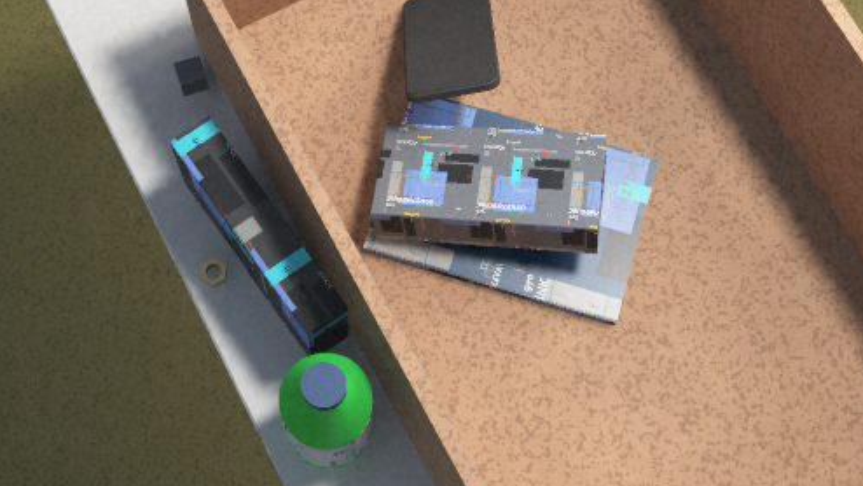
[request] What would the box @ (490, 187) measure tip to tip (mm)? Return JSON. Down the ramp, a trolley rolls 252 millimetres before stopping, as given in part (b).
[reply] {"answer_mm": 170}
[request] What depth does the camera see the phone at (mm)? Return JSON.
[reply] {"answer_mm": 1100}
